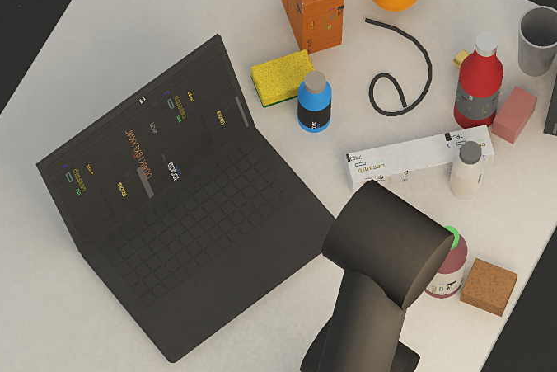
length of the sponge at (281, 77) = 0.09m
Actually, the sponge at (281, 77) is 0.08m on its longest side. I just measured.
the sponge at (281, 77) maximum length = 0.08m
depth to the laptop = 3.1m
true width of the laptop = 0.28m
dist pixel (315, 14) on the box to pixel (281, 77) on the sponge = 0.11m
